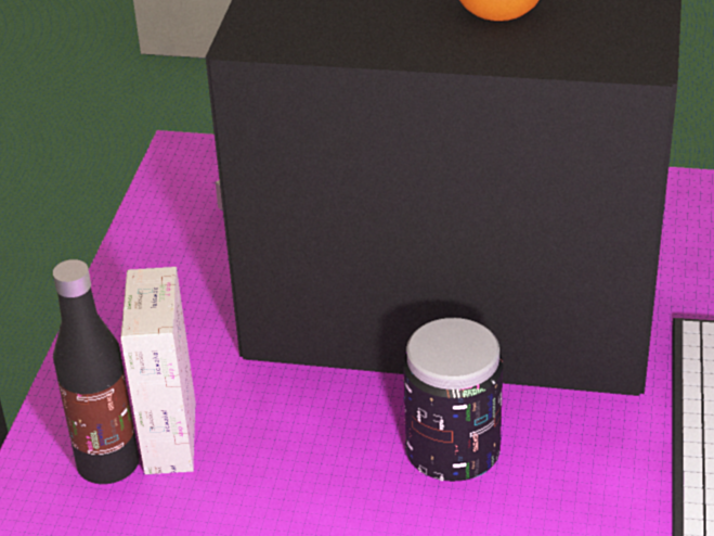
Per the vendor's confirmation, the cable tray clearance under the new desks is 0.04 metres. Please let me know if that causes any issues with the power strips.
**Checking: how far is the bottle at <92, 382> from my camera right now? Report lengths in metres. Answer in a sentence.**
The depth of the bottle at <92, 382> is 1.4 metres.

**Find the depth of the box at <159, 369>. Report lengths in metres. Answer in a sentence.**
The camera sees the box at <159, 369> at a depth of 1.4 metres.

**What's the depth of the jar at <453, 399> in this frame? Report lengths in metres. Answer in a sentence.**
Along the camera's viewing axis, the jar at <453, 399> is 1.39 metres out.

